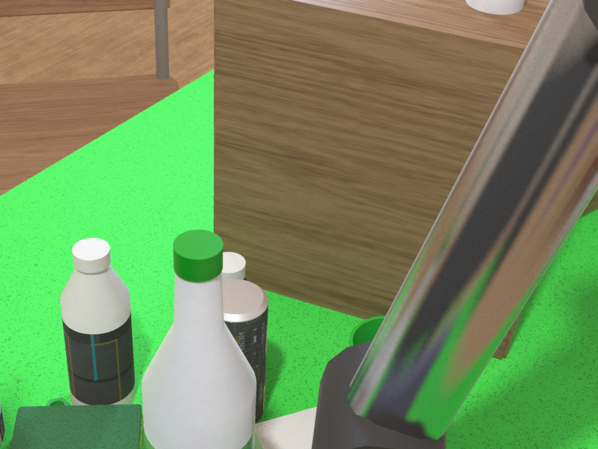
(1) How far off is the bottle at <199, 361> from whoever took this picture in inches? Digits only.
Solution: 25.3
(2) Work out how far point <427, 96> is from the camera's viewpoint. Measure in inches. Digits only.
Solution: 34.2
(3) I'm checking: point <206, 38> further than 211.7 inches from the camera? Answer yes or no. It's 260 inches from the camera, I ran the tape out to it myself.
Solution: Yes
